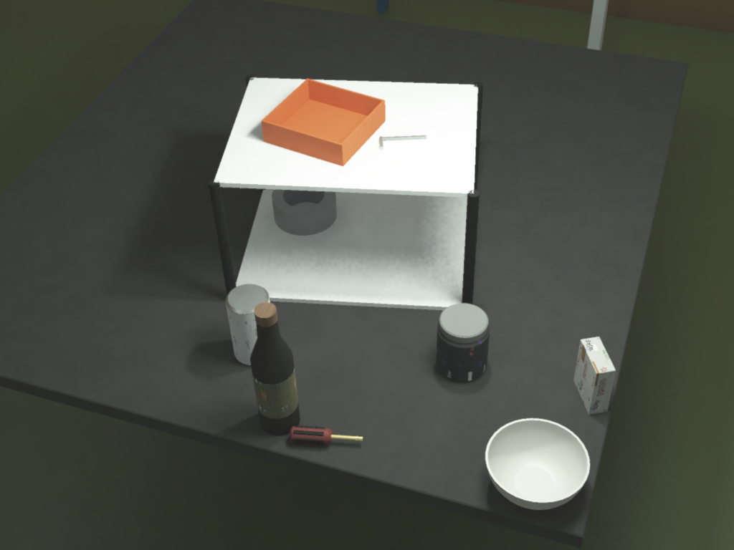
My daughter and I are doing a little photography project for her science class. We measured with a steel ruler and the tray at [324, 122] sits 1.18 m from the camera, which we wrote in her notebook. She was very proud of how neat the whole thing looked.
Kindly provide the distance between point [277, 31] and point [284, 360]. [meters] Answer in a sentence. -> Measured in 3D, the distance from point [277, 31] to point [284, 360] is 0.87 m.
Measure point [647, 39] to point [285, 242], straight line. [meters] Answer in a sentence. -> Taking depth into account, point [647, 39] and point [285, 242] are 1.64 m apart.
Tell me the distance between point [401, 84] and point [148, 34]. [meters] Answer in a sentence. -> Point [401, 84] and point [148, 34] are 1.62 m apart.
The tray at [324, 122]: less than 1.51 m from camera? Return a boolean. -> True
